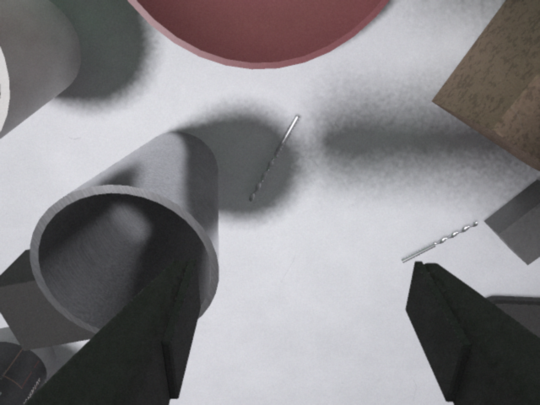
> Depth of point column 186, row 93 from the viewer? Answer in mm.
228 millimetres
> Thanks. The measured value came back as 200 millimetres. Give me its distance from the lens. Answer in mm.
200 millimetres
